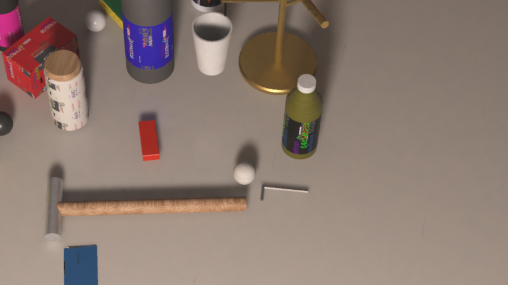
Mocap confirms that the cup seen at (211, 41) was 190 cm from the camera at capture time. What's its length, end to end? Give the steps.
Depth = 190.0 cm, as given
Endpoints: (211, 12), (211, 75)
Apparent size = 75 - 12 = 63 px
Focal length: about 1160 px
Real size = depth * apparent size / focal length = 190.0 * 63 / 1160 = 10.3 cm
